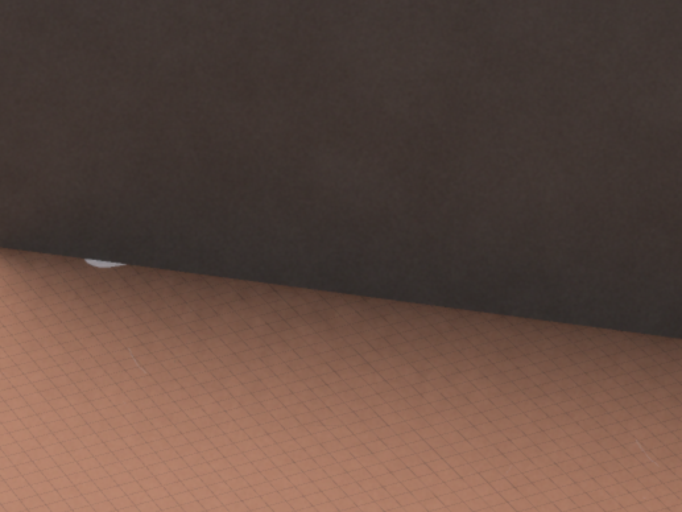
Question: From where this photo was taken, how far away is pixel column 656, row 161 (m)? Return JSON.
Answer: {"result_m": 1.65}

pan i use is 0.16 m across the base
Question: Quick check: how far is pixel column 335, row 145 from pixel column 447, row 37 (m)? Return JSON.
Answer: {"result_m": 0.08}

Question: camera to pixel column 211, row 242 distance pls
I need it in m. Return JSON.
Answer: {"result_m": 1.73}

